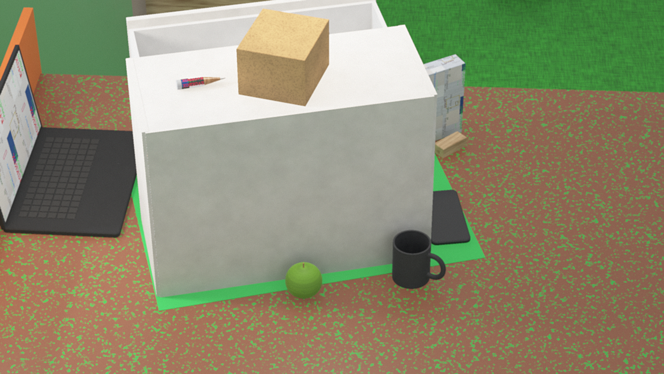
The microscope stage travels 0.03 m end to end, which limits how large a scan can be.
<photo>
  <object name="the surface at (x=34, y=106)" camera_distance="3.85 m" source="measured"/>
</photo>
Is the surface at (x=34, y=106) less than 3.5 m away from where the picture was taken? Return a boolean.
false
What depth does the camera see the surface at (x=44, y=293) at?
3.45 m
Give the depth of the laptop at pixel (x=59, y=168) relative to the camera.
3.77 m
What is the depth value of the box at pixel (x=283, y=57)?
3.19 m
